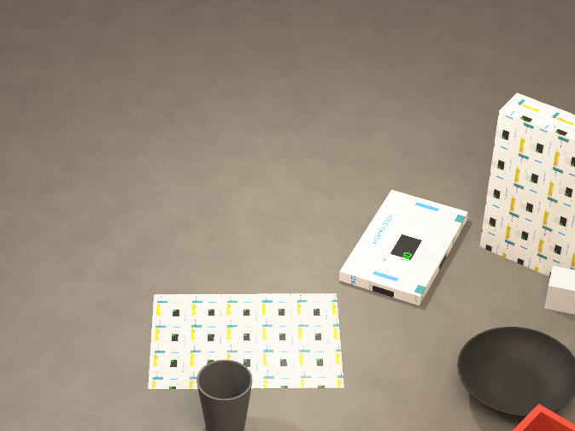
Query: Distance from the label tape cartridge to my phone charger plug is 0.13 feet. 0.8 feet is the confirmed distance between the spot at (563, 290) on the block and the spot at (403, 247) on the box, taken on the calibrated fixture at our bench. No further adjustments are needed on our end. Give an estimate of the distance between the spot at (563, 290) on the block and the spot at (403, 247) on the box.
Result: The direct distance between the spot at (563, 290) on the block and the spot at (403, 247) on the box works out to 0.8 feet.
